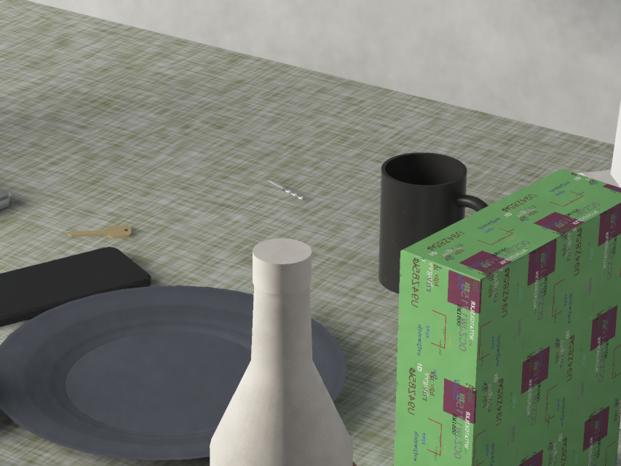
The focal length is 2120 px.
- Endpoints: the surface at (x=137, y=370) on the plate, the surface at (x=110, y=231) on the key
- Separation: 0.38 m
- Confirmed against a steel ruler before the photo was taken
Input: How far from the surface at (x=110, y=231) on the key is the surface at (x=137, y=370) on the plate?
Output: 0.38 m
